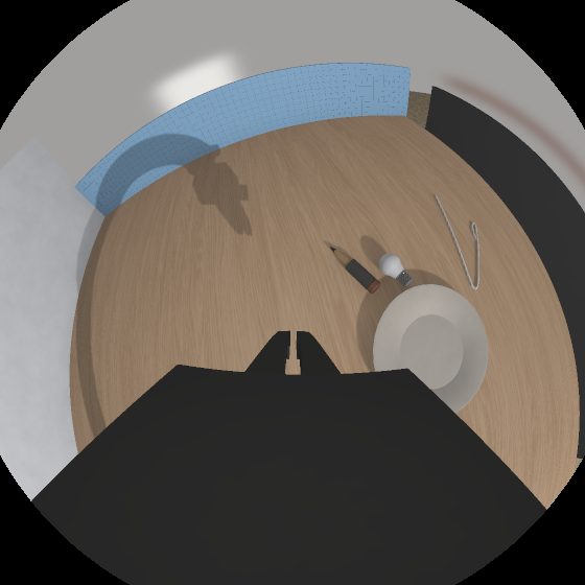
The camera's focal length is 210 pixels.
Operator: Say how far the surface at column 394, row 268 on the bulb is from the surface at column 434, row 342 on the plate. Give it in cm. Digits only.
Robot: 10.6
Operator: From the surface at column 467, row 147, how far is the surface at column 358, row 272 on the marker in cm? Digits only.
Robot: 66.7
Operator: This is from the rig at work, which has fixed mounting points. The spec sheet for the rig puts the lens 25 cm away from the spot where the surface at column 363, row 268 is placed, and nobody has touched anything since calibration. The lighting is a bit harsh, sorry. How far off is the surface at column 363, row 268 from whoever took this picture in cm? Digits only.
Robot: 25
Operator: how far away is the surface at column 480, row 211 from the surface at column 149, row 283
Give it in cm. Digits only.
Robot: 66.4
